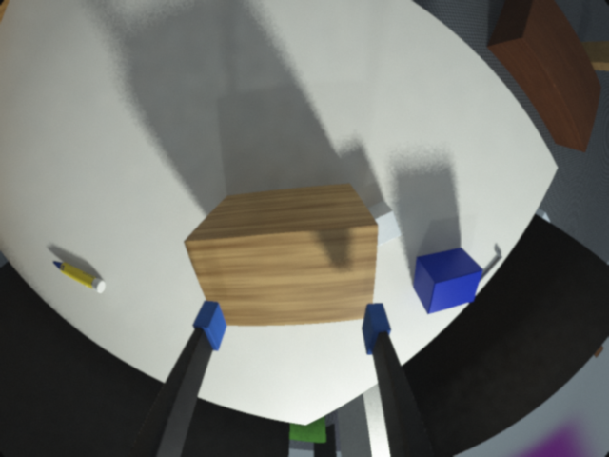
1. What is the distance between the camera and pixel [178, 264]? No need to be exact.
around 0.2 meters
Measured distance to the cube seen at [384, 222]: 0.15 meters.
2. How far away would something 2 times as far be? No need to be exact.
0.3 meters
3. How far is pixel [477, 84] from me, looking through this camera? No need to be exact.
around 0.12 meters
